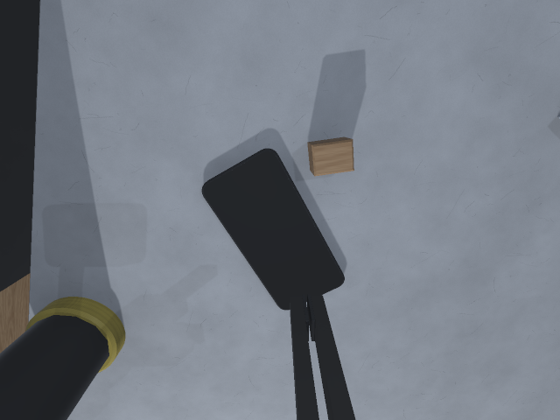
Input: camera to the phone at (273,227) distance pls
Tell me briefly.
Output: Depth: 24.3 cm.
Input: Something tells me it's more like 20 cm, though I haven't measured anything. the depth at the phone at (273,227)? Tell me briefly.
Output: Roughly 24.3 cm.
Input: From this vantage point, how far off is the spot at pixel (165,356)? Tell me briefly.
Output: 30.1 cm, roughly.
